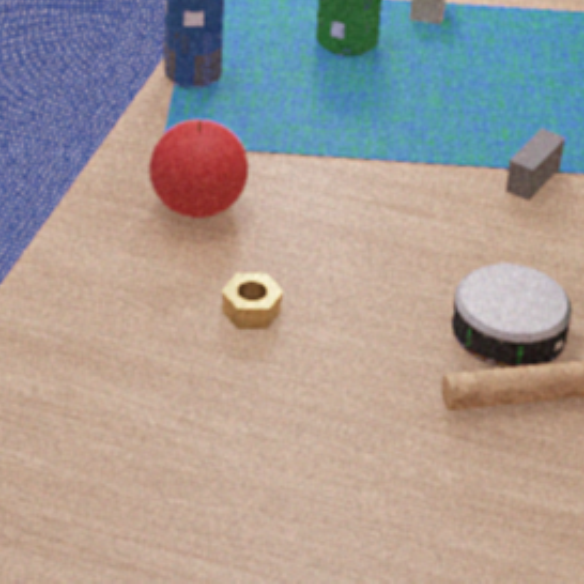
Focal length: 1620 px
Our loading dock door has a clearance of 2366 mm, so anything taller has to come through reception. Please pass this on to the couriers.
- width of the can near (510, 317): 84 mm.
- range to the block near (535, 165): 1327 mm.
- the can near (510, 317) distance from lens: 1162 mm.
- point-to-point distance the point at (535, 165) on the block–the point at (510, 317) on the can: 198 mm.
